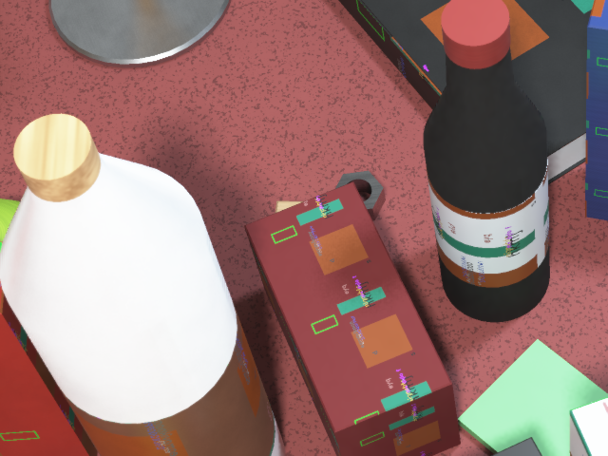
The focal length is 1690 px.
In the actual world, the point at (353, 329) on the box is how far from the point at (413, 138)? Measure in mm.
Roughly 182 millimeters
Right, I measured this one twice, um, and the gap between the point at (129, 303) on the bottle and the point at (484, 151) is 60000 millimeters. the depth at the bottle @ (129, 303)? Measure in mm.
Roughly 673 millimeters
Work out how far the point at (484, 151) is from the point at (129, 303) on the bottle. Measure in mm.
Roughly 204 millimeters. The 60000 millimeters figure must have the wrong number or unit.
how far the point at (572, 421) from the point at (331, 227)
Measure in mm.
Roughly 221 millimeters
